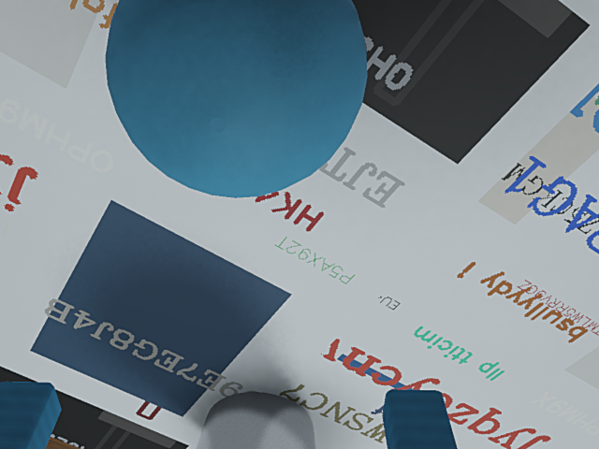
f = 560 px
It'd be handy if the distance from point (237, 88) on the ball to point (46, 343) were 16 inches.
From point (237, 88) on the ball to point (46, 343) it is 8 inches.
